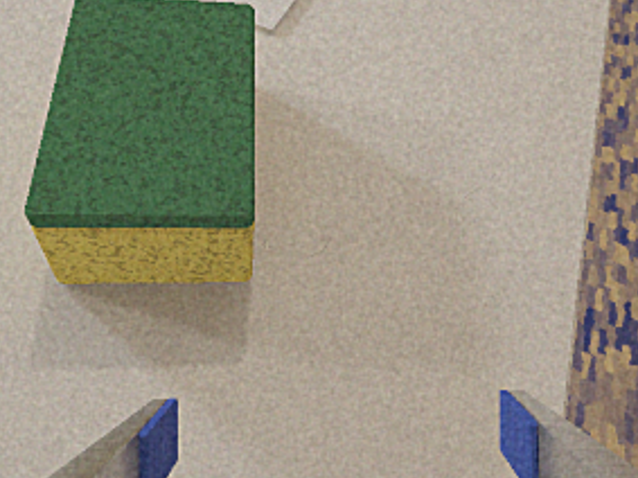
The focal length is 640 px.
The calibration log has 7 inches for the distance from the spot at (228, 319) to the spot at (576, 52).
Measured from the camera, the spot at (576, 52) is 9.9 inches away.
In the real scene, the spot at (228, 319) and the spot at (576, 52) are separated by 7 inches, point to point.
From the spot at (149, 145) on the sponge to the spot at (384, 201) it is 3 inches.
